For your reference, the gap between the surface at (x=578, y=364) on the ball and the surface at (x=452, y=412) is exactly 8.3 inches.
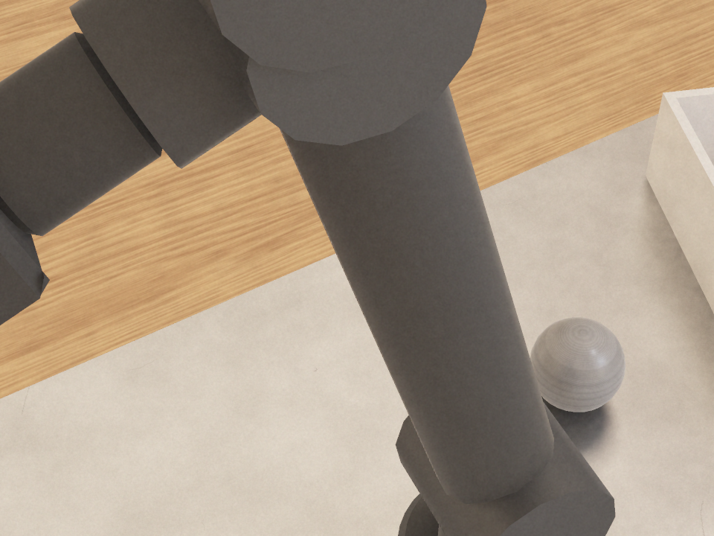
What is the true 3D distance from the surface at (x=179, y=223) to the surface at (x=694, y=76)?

35.6 inches

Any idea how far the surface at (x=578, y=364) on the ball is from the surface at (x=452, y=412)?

I'll go with the given 8.3 inches.

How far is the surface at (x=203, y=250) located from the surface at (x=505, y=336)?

60.3 inches

